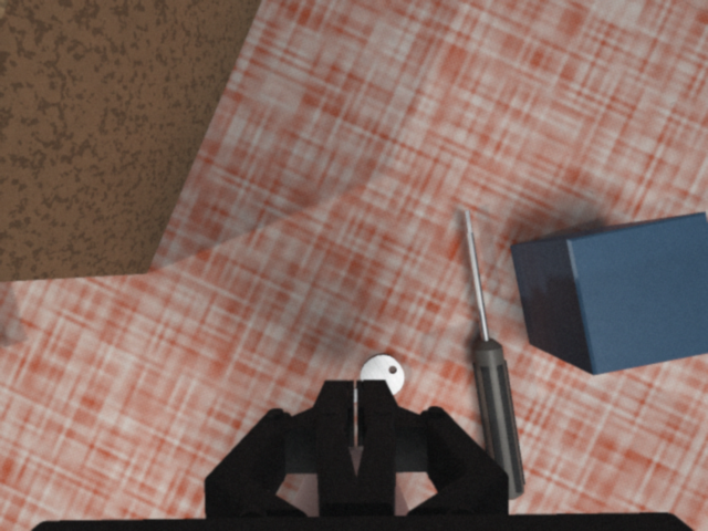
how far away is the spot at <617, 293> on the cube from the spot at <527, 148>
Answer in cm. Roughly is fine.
8 cm
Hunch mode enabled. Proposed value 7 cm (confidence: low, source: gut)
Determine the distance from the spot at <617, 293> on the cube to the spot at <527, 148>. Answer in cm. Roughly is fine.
8 cm
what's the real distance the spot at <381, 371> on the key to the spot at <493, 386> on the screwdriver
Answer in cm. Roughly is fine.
5 cm
